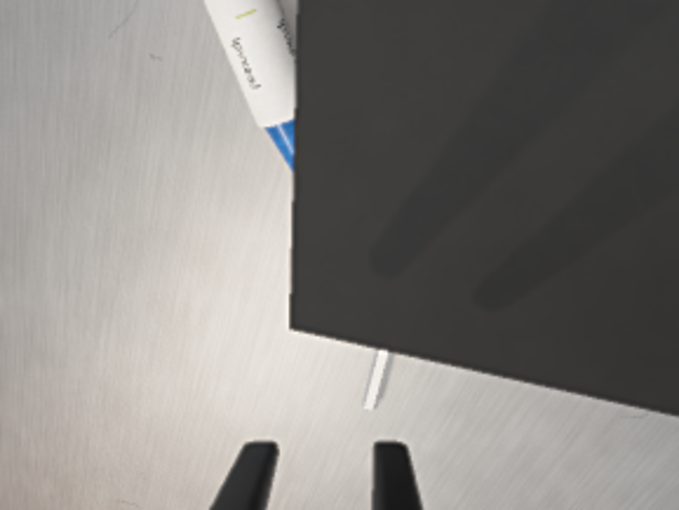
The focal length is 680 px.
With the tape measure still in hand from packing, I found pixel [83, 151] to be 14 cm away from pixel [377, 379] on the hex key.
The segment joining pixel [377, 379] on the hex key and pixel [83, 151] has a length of 14 cm.
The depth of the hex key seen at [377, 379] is 27 cm.
